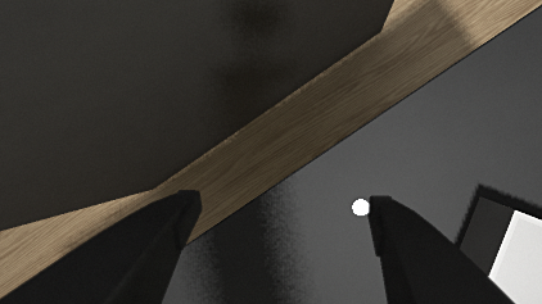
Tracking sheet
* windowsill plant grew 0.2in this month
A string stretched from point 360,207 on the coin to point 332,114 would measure 37.8in.
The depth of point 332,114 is 52.2in.
